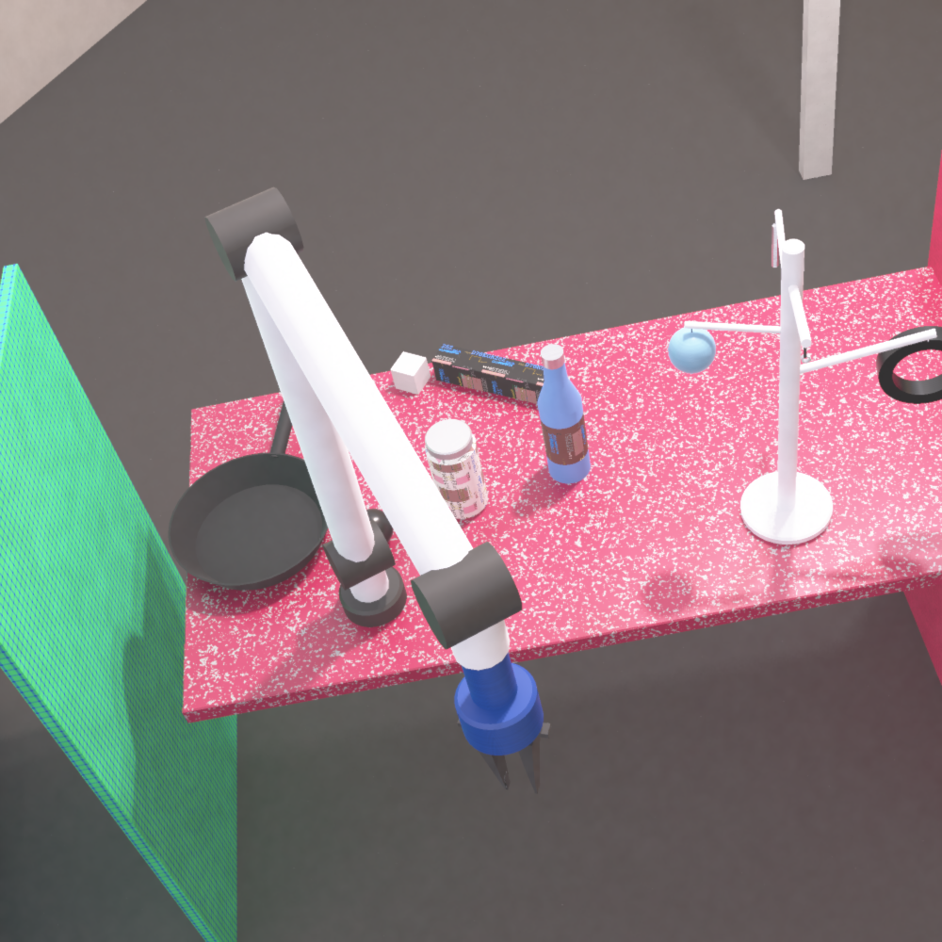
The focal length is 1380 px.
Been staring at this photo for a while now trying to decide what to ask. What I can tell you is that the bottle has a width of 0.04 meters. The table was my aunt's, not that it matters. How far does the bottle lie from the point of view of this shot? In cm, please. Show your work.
Actual span = 4.0 cm (from the question)
Opposite edges: (540, 416), (582, 410)
Apparent span = sqrt((582 - 540)**2 + (416 - 410)**2) = 42 px
Depth = focal length * actual span / apparent span = 1380 * 4.0 / 42 = 131.4 cm
